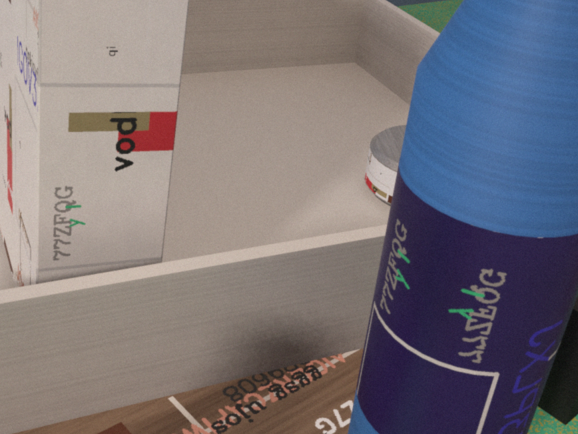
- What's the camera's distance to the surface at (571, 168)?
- ~24 cm.
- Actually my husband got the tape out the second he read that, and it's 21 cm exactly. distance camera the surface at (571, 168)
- 21 cm.
